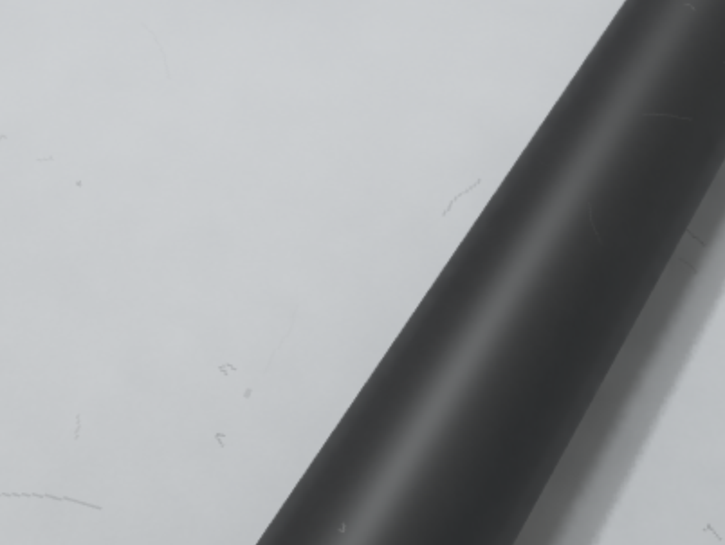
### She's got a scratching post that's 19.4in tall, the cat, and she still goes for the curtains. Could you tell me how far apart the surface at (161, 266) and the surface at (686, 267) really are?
From the surface at (161, 266) to the surface at (686, 267) it is 3in.

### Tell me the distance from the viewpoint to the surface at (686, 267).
The camera is separated from the surface at (686, 267) by 9.7in.

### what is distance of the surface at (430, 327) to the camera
The depth of the surface at (430, 327) is 8.1in.

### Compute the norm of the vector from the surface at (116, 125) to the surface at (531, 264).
The Euclidean distance from the surface at (116, 125) to the surface at (531, 264) measures 3.2in.

